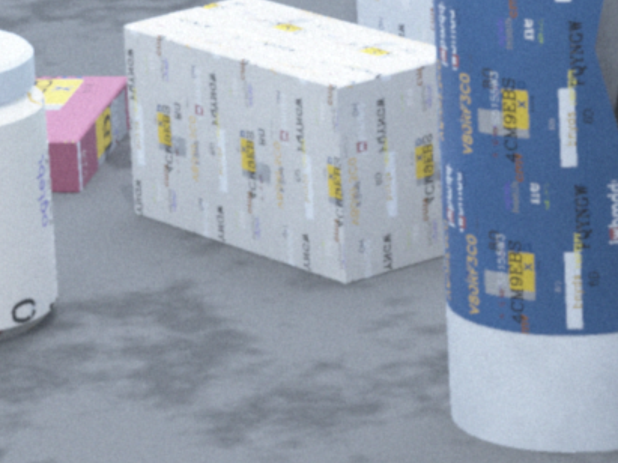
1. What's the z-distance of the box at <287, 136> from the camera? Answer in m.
1.83 m.
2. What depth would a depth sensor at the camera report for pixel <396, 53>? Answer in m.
1.84 m.
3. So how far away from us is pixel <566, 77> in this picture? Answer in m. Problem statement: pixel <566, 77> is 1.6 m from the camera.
1.6 m.
